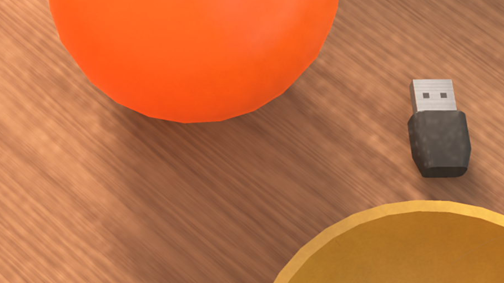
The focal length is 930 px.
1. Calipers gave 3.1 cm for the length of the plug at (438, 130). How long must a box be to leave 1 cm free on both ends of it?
5.1 cm
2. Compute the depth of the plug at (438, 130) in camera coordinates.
About 27.2 cm
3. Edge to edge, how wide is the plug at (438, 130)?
About 1.7 cm
